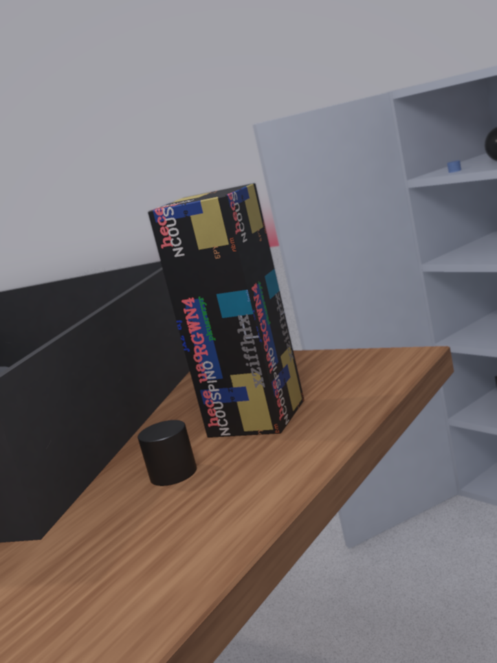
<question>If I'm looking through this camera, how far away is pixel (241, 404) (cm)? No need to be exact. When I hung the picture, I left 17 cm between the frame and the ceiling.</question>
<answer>around 62 cm</answer>
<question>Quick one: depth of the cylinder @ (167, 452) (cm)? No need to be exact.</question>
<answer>around 56 cm</answer>
